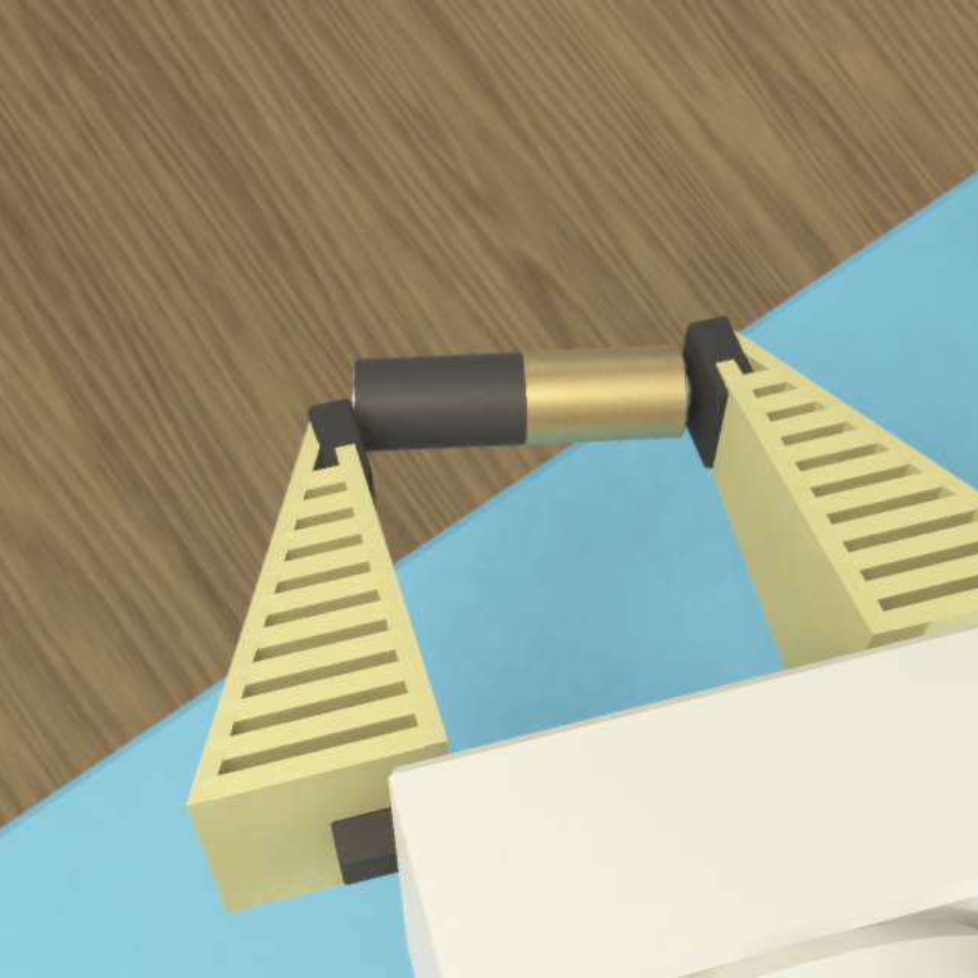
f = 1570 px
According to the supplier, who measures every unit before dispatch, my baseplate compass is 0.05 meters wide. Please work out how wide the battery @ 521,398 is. 0.014 meters
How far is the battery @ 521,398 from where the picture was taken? 0.234 meters
